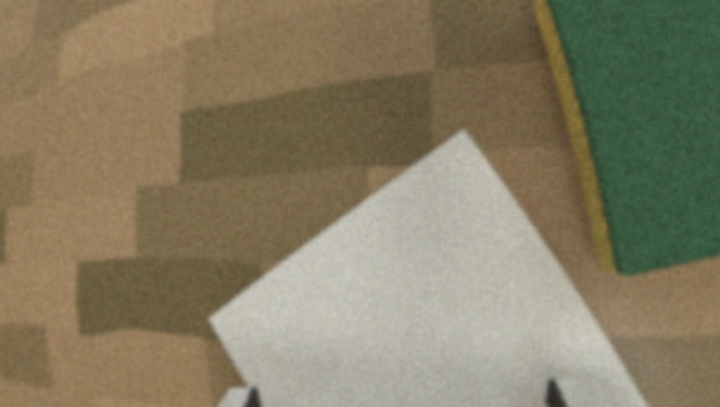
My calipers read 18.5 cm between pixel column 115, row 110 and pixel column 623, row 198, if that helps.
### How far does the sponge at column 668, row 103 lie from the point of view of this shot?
10.1 cm.

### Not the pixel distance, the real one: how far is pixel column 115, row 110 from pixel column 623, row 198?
18.5 cm.

